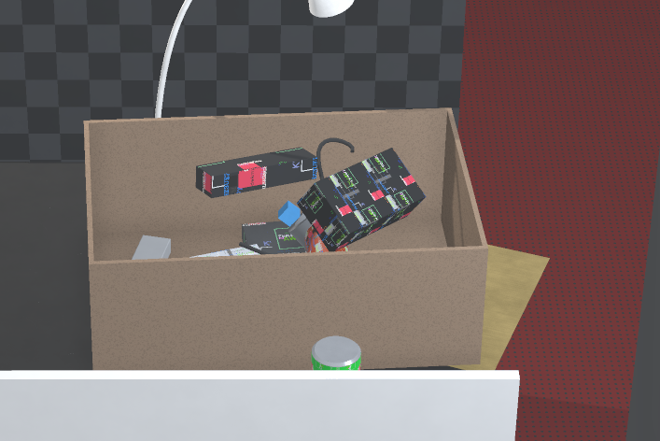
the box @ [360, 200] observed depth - 3.86 metres
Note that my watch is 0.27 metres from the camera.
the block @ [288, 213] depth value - 4.06 metres
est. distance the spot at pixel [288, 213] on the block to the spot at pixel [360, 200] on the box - 0.23 metres
